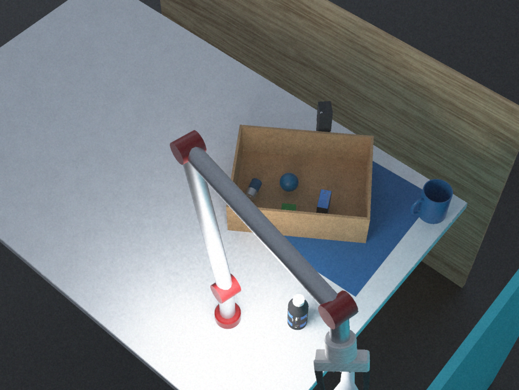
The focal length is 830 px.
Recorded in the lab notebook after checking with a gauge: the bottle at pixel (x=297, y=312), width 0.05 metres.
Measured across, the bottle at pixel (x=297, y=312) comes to 0.05 metres.
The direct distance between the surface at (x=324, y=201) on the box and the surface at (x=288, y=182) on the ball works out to 0.12 metres.
